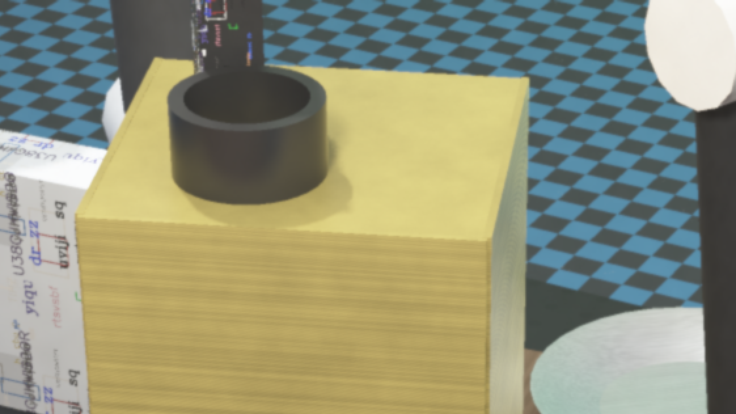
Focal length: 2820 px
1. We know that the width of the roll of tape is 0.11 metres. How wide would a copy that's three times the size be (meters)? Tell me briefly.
It works out to 0.33 metres.
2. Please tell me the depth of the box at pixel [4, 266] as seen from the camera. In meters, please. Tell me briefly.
The depth of the box at pixel [4, 266] is 2.41 metres.
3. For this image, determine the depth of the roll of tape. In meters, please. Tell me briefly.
Seen from the camera, the roll of tape lies at a depth of 1.96 metres.
